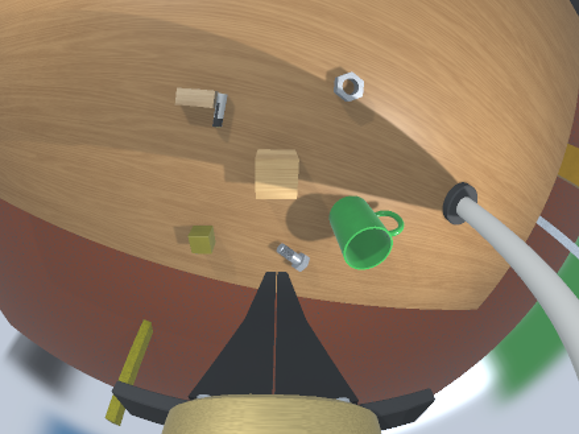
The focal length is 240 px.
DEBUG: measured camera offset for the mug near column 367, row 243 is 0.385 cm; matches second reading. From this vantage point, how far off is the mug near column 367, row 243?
That 0.385 cm doesn't fit this picture. I'd estimate 0.385 metres.

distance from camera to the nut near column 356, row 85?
The depth is 0.297 metres.

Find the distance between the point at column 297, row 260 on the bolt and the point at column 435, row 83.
Roughly 0.397 metres.

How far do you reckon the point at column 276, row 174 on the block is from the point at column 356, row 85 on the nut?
Roughly 0.176 metres in a straight line.

